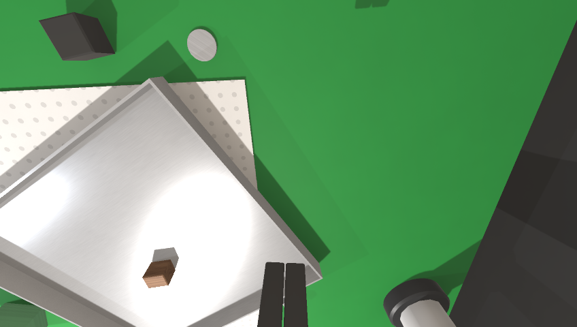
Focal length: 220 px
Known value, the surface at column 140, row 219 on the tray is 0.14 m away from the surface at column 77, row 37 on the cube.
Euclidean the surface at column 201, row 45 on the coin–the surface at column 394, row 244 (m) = 0.26
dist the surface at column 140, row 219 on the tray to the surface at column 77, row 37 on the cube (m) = 0.14
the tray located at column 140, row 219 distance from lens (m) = 0.19
